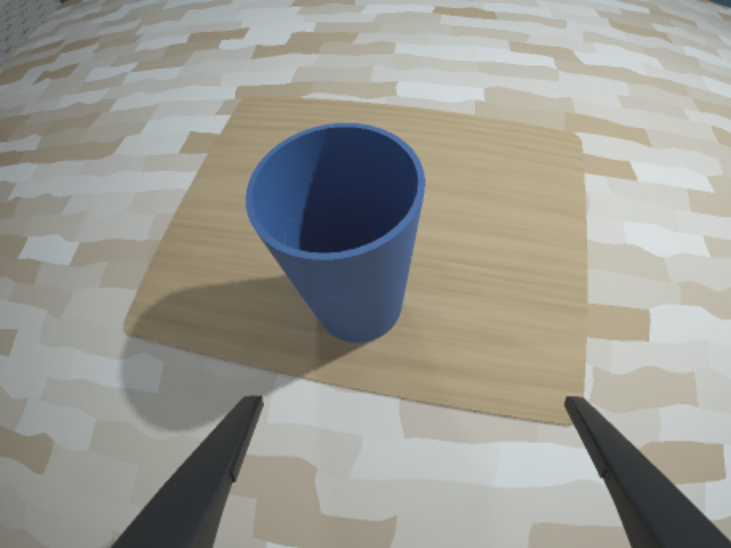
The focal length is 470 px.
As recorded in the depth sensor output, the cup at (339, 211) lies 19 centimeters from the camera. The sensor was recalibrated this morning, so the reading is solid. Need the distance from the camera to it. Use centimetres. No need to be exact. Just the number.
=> 19
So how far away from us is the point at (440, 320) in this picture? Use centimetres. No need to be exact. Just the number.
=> 21
